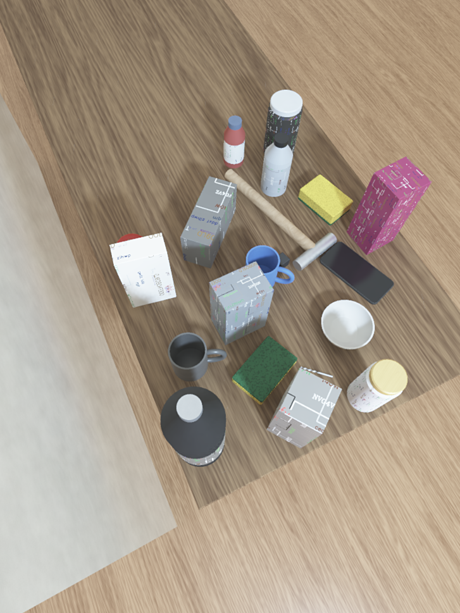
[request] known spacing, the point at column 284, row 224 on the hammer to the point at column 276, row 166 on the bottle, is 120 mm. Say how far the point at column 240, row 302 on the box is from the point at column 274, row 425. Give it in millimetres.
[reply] approximately 210 mm
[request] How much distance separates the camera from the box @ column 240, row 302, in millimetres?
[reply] approximately 700 mm
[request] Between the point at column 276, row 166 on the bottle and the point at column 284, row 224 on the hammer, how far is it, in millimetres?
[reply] 120 mm
